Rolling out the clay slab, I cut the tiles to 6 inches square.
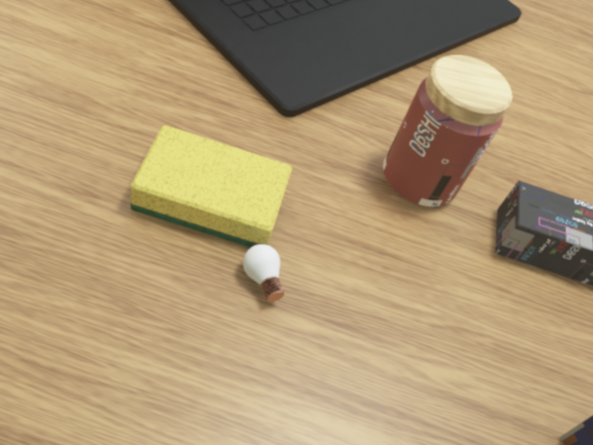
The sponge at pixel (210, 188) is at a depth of 17 inches.
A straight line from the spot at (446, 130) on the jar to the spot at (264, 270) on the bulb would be 6 inches long.
